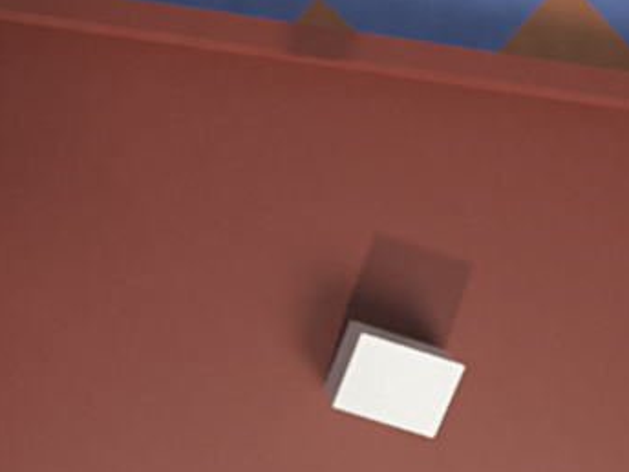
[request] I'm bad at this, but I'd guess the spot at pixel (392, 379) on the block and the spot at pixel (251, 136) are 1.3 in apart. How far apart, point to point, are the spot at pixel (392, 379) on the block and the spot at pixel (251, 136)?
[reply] 2.6 in.
